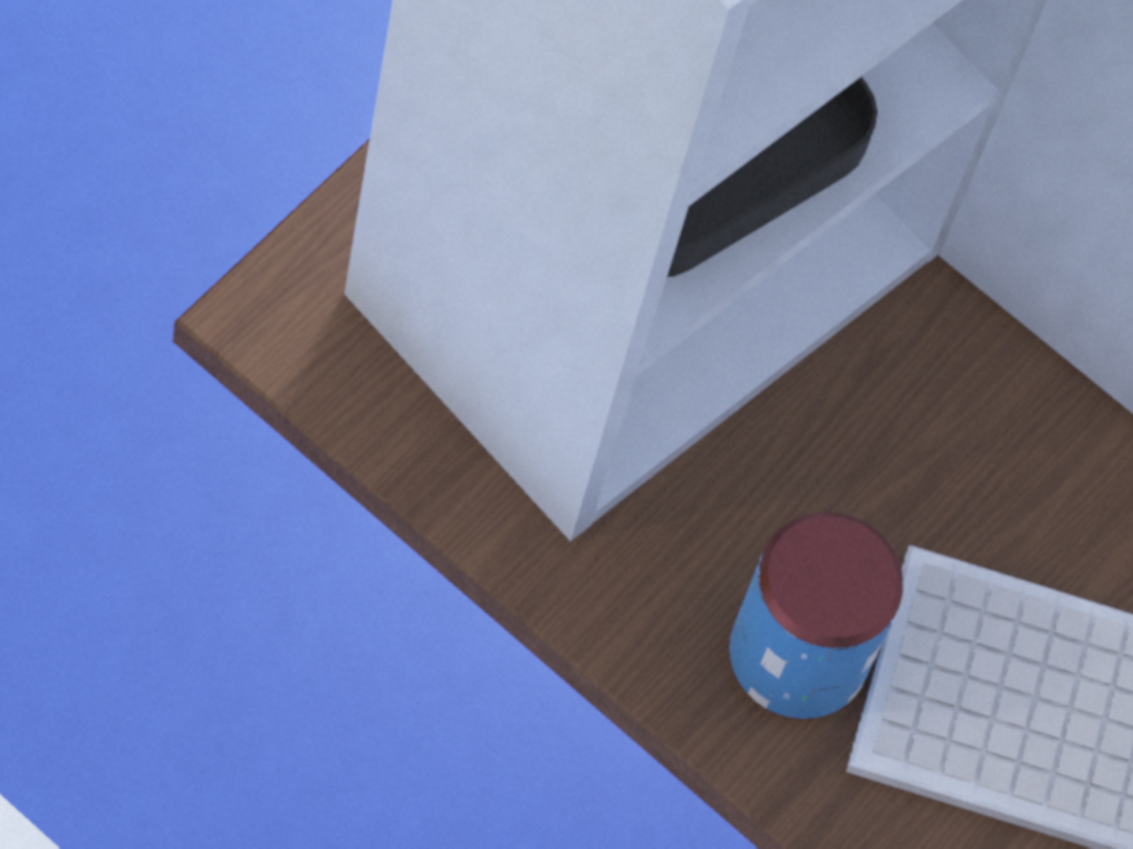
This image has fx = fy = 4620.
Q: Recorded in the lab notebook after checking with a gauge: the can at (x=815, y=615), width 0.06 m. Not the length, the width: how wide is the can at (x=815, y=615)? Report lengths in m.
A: 0.06 m
